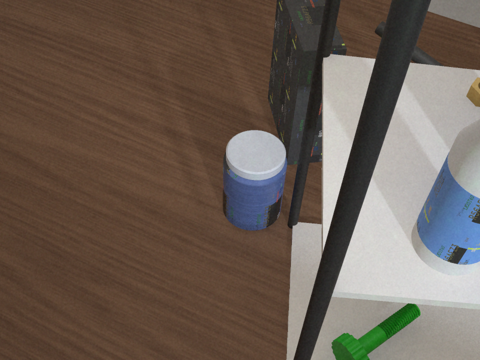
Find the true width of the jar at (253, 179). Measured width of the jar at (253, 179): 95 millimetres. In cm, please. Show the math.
Actual size = 9.5 cm (as stated)
No estimate is needed, so the answer is 9.5 cm.
